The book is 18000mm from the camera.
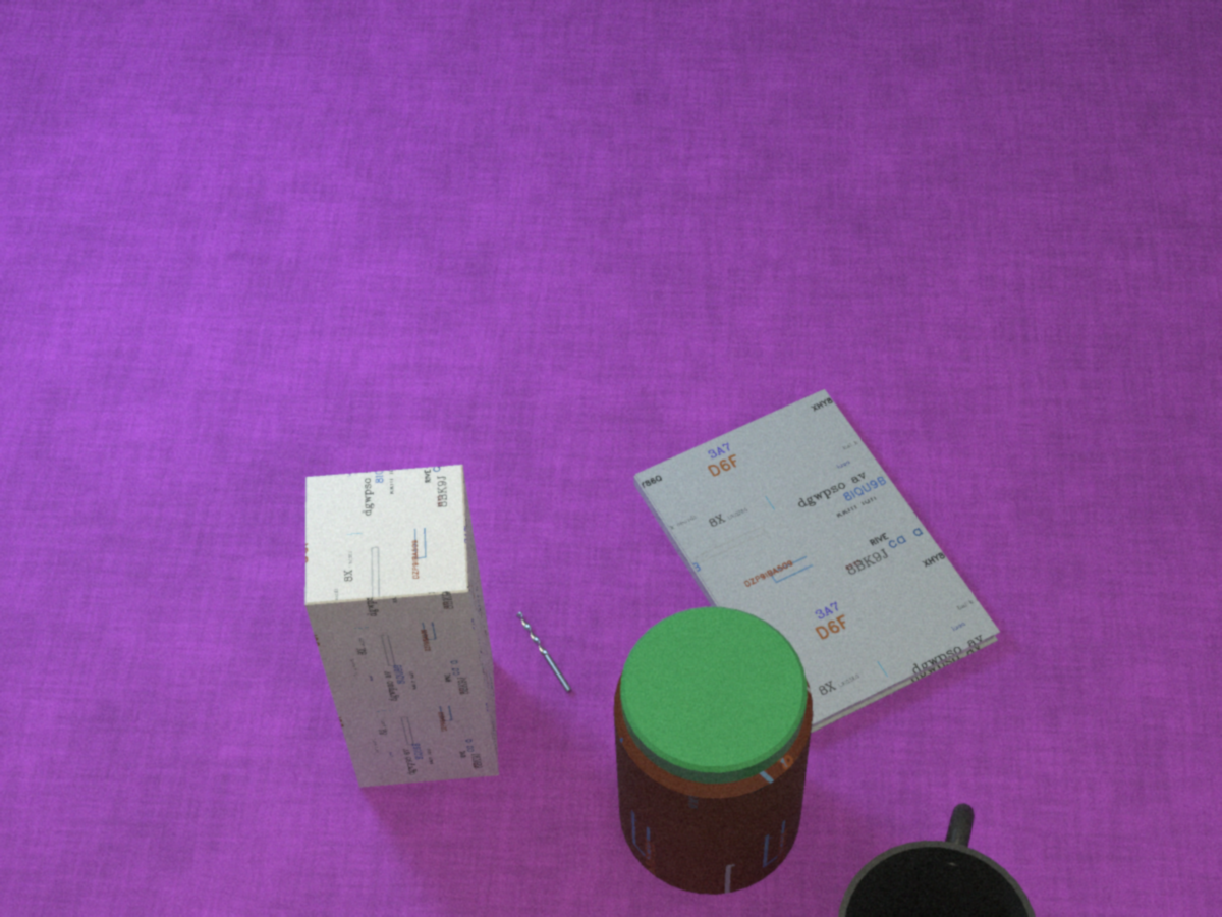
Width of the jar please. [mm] ~85mm
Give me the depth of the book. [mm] I think there's been a mix-up: it looks like 1092mm, not 18000mm.
